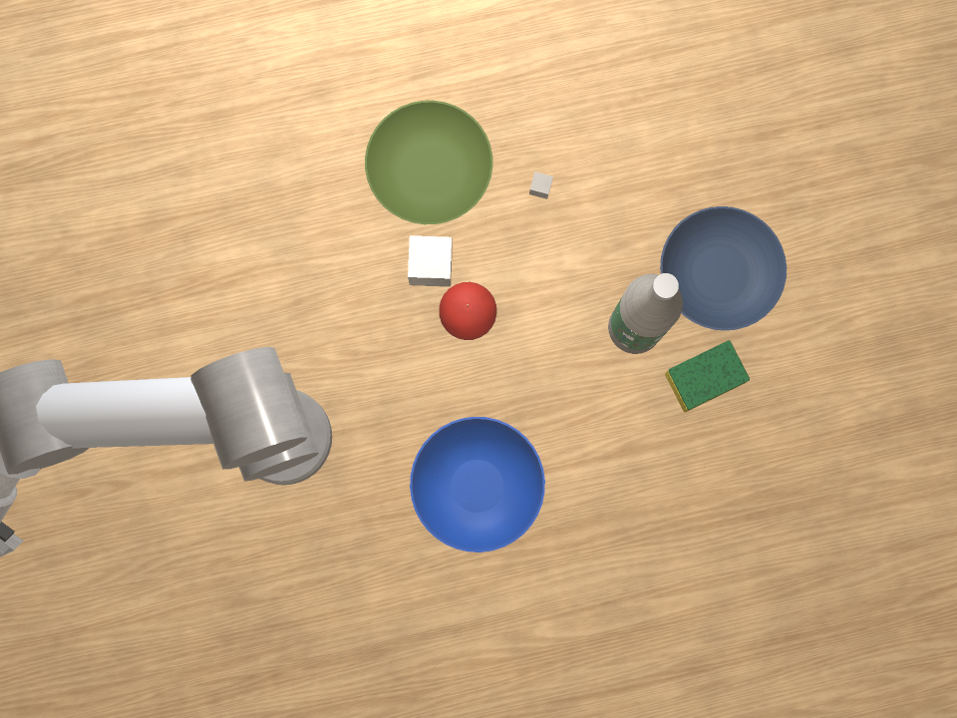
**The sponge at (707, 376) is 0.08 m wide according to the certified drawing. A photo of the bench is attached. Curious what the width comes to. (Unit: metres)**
0.08 m

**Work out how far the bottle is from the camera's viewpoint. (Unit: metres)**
2.18 m

